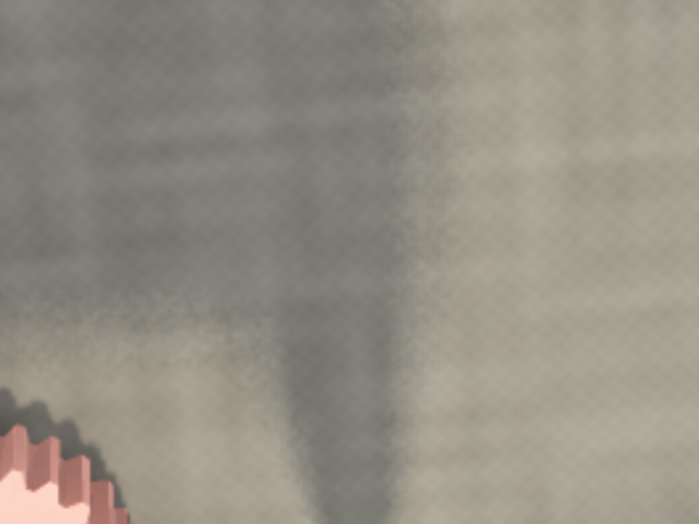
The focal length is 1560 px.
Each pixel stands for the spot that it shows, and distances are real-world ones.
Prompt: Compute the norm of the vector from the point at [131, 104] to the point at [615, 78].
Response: 4.5 centimeters

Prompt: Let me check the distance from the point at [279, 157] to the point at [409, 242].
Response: 1.5 centimeters

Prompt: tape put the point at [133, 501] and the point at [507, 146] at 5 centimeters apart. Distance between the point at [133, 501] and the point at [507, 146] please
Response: 5 centimeters

